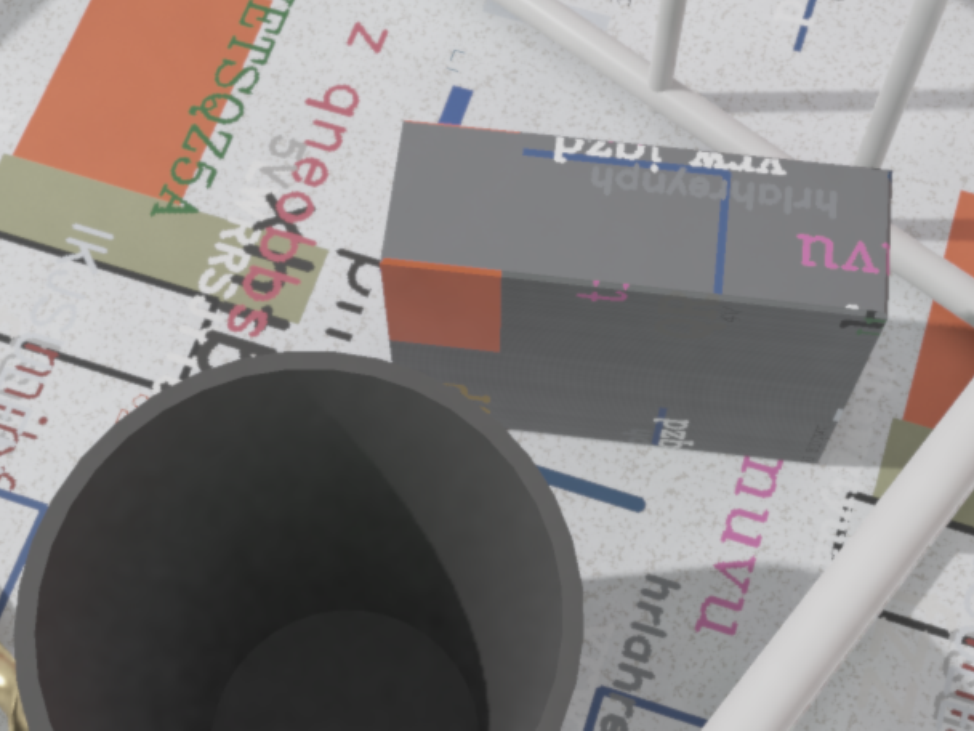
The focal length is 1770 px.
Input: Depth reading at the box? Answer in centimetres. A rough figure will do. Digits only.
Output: 29
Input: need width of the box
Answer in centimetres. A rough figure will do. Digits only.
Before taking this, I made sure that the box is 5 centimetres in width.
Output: 5
